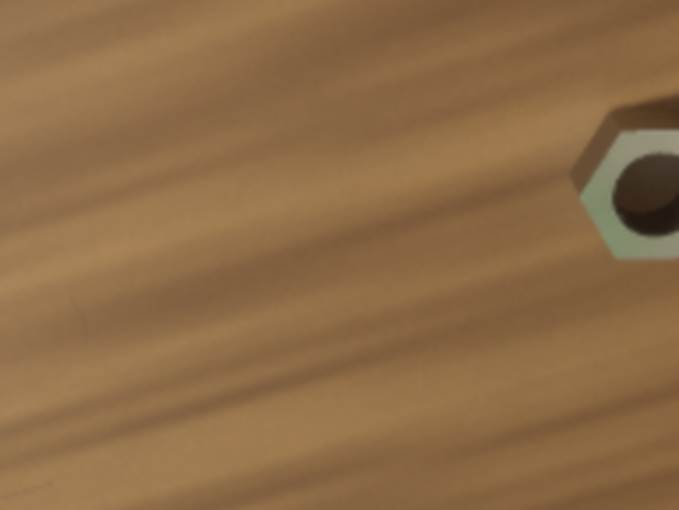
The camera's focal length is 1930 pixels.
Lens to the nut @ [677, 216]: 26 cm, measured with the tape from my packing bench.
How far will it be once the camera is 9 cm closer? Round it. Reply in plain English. Going by the figure you gave, it's 17 cm.
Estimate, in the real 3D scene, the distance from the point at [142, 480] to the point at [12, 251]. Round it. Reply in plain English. Going straight from the point at [142, 480] to the point at [12, 251] covers 4 cm.
